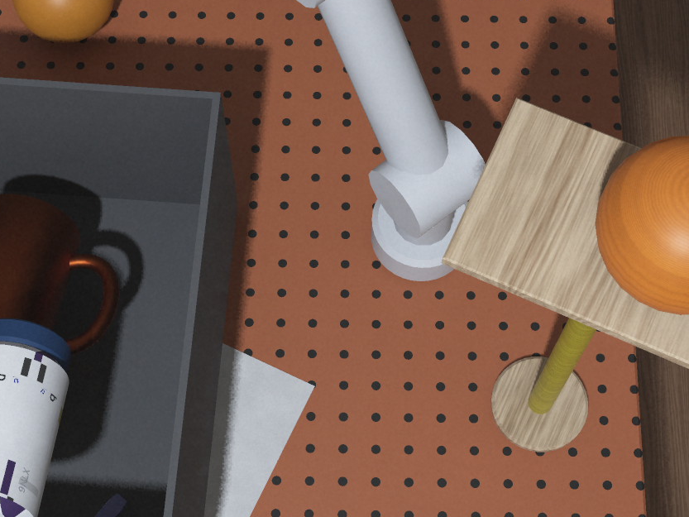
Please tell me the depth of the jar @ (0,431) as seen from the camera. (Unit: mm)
About 768 mm from the camera.
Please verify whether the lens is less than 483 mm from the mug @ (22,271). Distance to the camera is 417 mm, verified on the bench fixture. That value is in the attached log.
Yes
